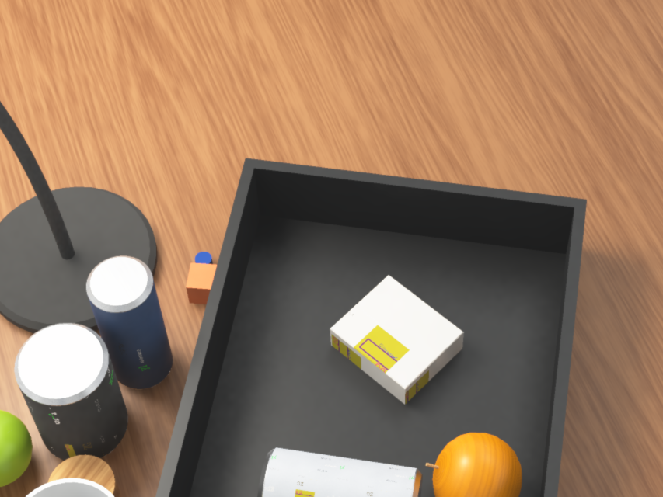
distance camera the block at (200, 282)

127.4 cm

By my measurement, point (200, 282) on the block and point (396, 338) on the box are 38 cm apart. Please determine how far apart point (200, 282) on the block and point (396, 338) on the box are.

38 cm

